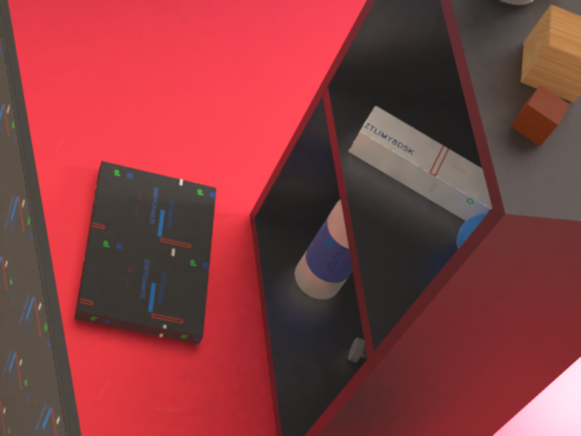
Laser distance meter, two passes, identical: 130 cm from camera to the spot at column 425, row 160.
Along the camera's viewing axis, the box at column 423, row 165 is 129.4 cm out.
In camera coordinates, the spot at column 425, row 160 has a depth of 130 cm.
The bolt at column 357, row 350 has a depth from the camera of 148 cm.
